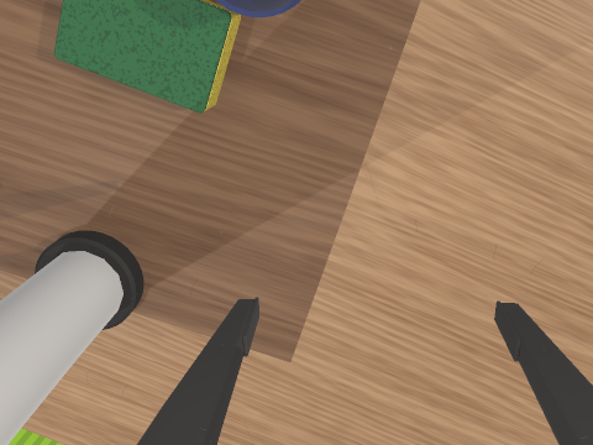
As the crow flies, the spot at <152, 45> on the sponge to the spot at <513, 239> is 12.4in.
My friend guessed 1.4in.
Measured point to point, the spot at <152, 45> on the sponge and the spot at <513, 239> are 12.4in apart.
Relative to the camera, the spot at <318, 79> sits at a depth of 16.1in.
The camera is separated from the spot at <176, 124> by 17.2in.
